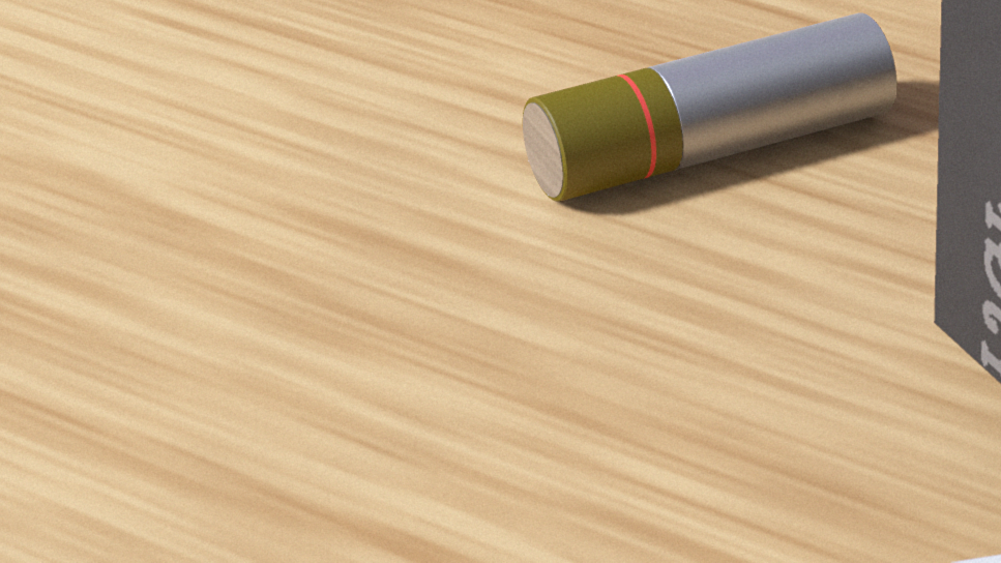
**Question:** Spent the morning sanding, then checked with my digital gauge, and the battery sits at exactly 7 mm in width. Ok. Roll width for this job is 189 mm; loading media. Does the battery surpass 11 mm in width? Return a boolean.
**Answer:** False

